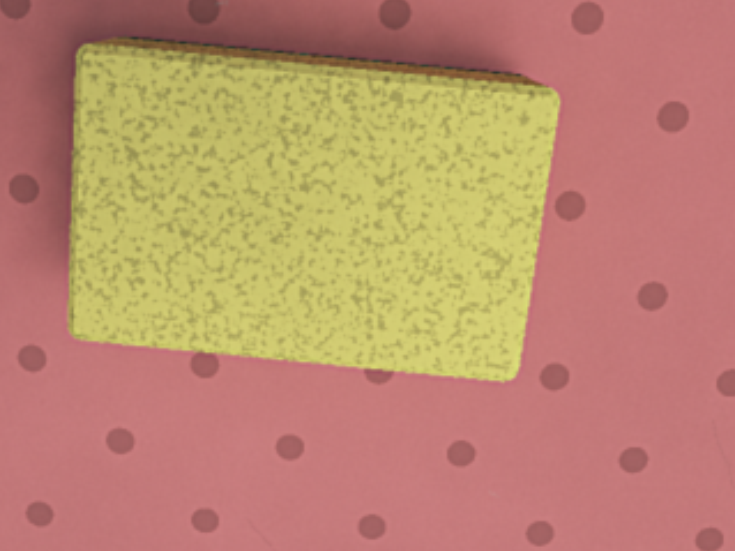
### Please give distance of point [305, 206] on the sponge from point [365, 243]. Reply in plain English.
I'd say 1.6 cm.

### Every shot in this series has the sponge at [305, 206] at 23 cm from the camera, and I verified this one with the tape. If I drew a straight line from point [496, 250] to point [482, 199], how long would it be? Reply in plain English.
1.3 cm

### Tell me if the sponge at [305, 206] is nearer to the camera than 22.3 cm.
Nope

